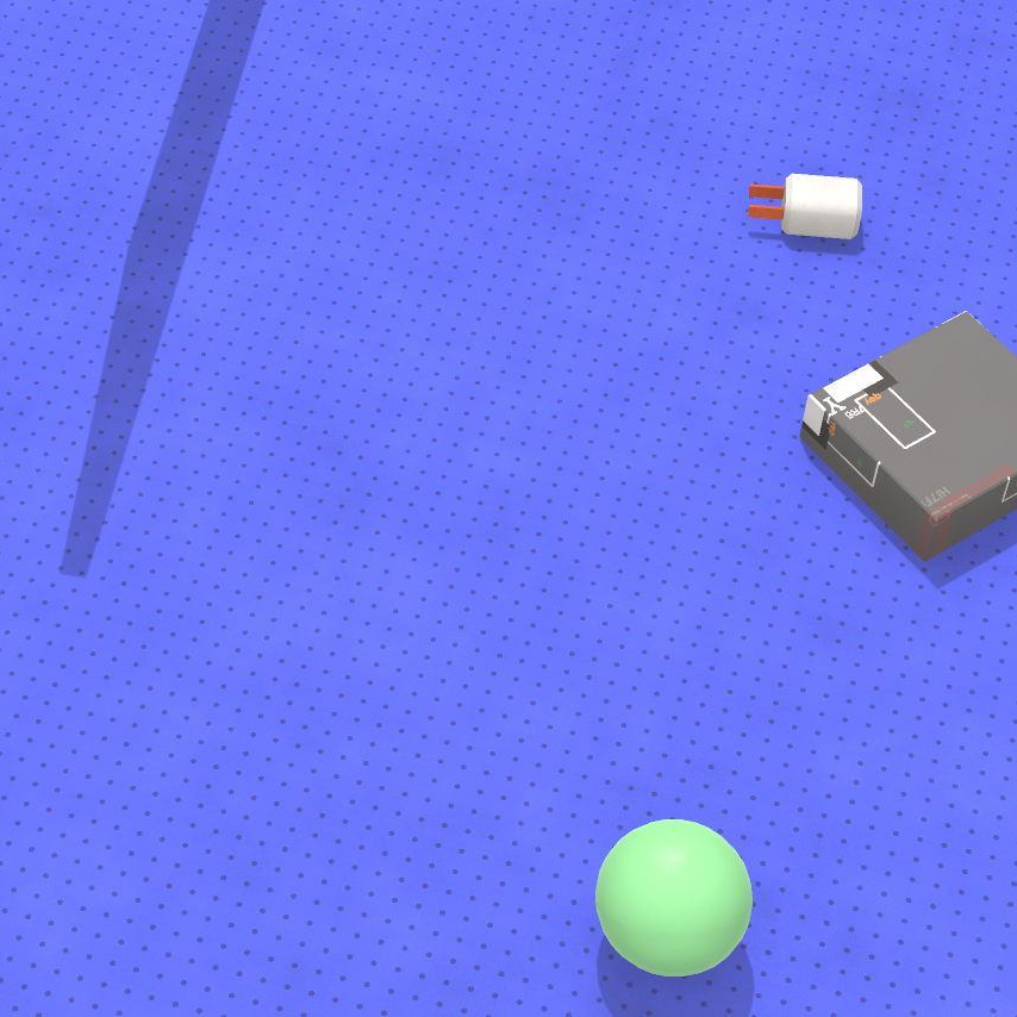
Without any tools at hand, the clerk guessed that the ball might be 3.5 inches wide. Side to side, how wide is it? 2.1 inches
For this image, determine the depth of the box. 40.3 inches
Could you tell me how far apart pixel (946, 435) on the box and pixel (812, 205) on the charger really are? 5.5 inches
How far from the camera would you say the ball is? 34.2 inches
